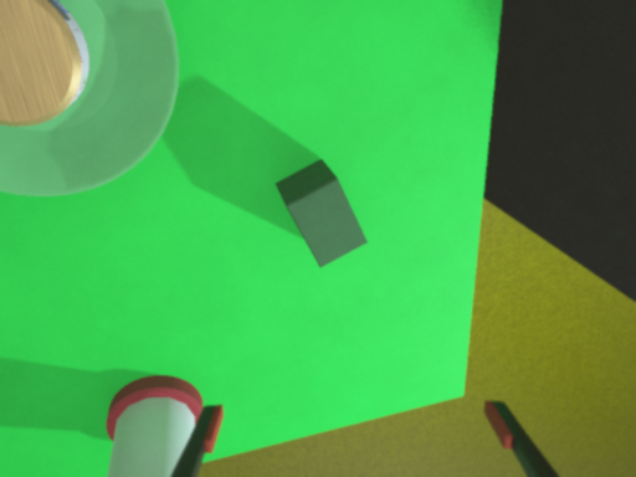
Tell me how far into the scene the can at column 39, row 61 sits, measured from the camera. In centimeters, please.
around 28.4 cm

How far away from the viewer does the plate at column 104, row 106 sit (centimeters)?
around 33.5 cm

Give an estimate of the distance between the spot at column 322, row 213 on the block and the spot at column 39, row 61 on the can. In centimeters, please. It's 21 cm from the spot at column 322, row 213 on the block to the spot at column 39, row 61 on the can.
21 cm

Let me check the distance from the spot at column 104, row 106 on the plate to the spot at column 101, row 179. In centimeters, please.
around 5.3 cm

